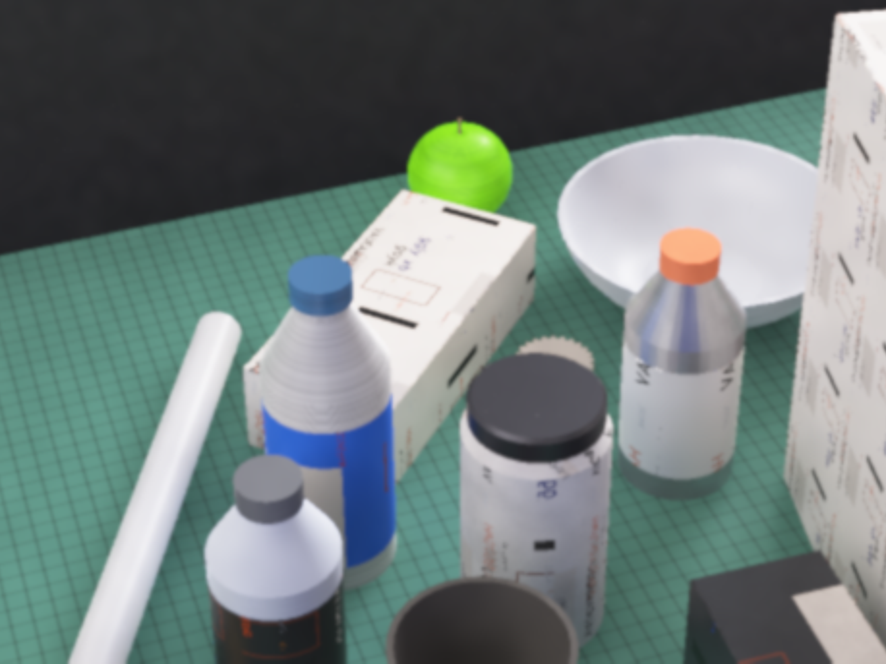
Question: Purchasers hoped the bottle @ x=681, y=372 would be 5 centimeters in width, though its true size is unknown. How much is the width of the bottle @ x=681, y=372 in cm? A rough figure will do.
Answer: 6

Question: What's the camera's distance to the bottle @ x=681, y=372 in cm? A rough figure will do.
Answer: 102

